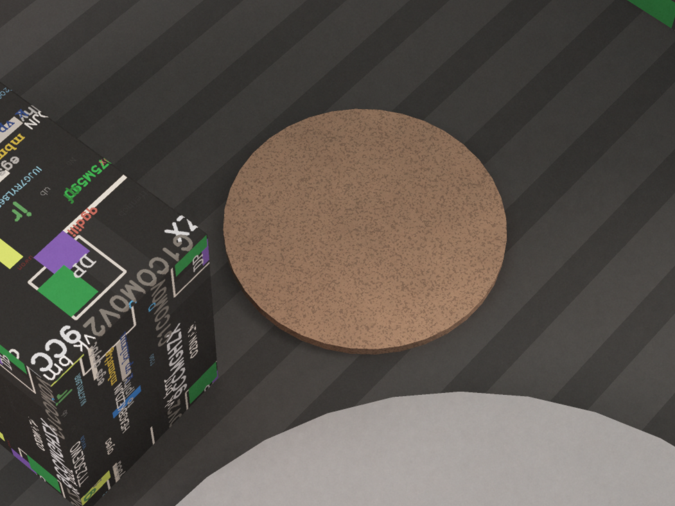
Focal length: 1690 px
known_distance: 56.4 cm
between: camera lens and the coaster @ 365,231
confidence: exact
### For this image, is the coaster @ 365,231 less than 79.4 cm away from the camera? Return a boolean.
True

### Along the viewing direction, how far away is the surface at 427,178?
57.6 cm

